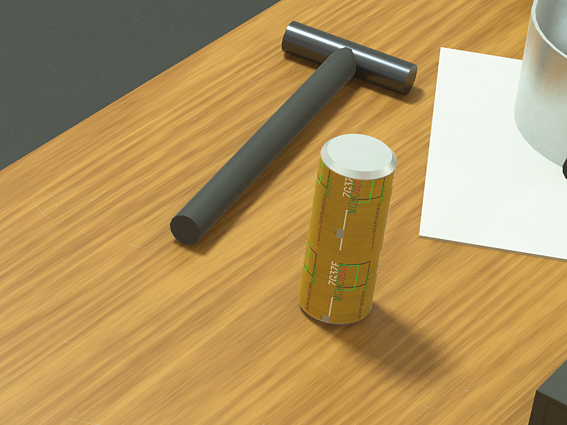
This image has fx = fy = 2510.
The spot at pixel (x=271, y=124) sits 1.9 m from the camera.
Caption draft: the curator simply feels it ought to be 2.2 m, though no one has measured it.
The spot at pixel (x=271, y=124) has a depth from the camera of 1.9 m.
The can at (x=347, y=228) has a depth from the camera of 1.7 m.
